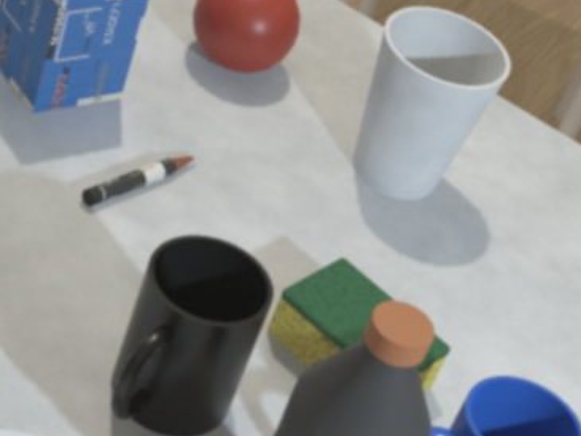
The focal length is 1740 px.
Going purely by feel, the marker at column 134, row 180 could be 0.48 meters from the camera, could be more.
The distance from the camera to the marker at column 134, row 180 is 1.116 meters.
